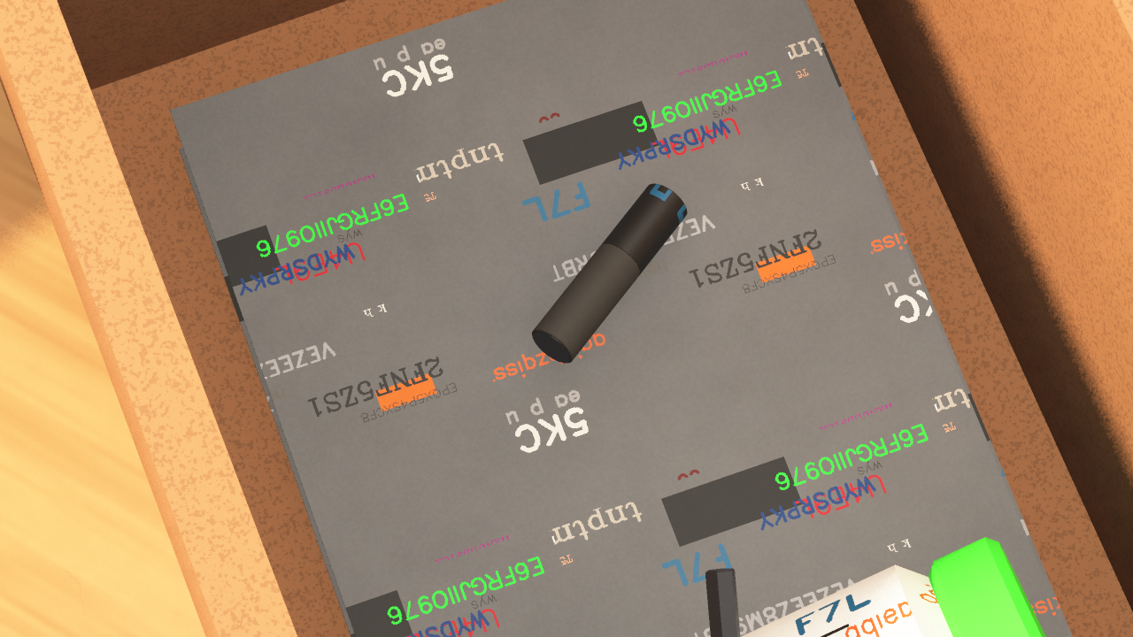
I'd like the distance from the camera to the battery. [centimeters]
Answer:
77.1
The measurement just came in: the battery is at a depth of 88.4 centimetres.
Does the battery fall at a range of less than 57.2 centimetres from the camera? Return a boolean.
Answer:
False
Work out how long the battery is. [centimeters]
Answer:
5.2
